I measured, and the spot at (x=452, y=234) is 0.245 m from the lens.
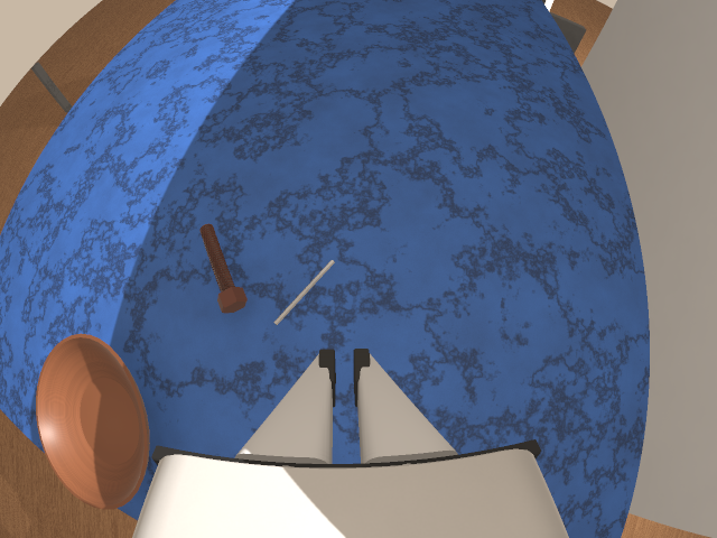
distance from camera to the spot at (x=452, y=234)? 0.245 m
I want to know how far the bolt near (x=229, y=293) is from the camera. Roughly 0.208 m
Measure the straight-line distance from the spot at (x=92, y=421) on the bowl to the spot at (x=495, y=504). Roughly 0.296 m
